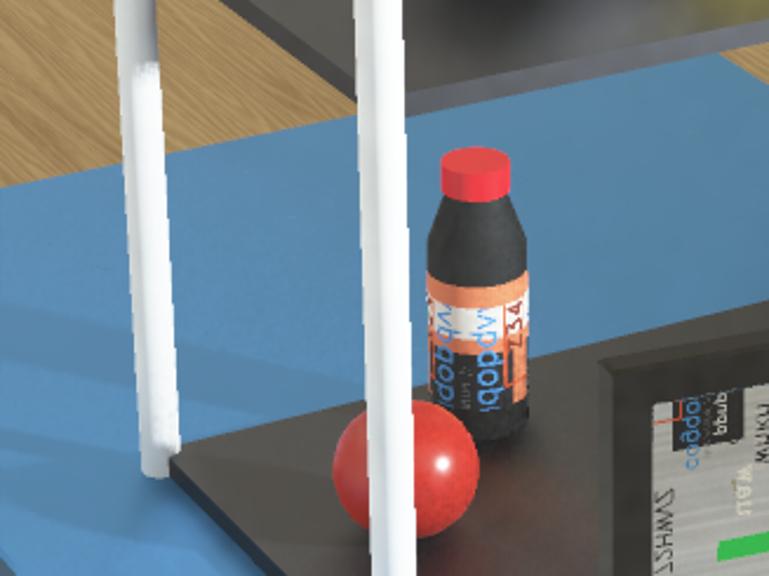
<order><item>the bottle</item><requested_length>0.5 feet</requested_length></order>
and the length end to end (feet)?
0.4 feet.

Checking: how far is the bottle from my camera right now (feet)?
5.6 feet.

